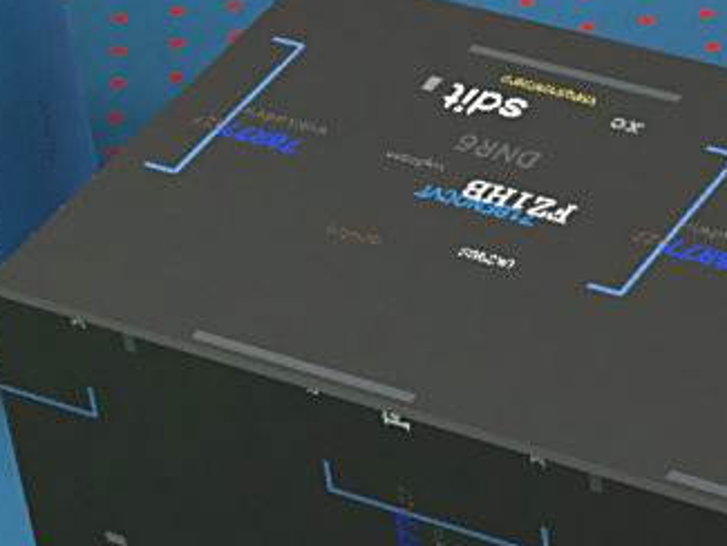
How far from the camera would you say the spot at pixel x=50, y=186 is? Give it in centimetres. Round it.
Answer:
About 60 cm
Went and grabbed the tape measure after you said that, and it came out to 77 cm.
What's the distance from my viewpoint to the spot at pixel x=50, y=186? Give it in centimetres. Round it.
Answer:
77 cm
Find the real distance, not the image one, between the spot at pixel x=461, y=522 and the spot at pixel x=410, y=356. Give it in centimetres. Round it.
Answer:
About 3 cm
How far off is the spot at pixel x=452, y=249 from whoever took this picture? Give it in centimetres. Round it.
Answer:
About 65 cm
